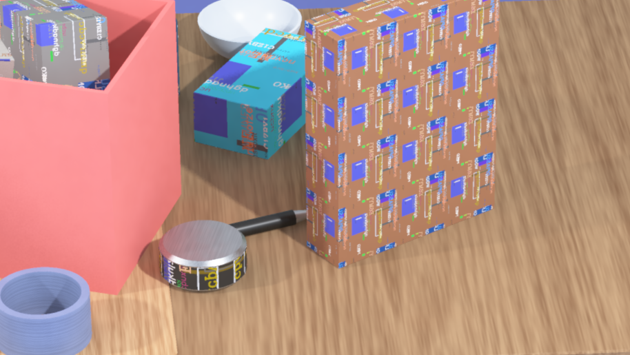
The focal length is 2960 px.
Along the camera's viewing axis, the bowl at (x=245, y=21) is 332 centimeters out.
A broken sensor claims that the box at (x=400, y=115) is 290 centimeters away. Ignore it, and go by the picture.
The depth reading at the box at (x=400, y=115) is 285 centimeters.
